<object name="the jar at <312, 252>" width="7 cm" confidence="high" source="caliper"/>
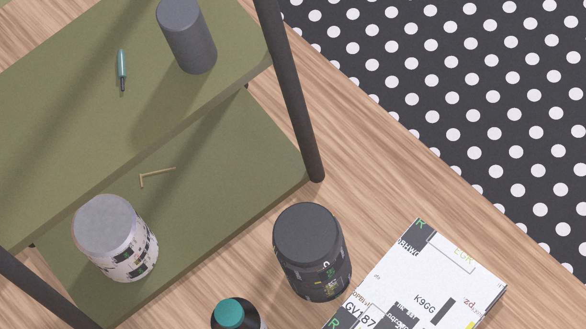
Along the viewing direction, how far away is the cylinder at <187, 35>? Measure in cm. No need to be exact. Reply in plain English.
Along the camera's viewing axis, the cylinder at <187, 35> is 96 cm out.
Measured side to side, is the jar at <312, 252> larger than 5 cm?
Yes
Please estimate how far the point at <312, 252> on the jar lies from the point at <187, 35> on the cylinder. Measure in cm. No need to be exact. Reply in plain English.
Measured in 3D, the distance from the point at <312, 252> on the jar to the point at <187, 35> on the cylinder is 29 cm.
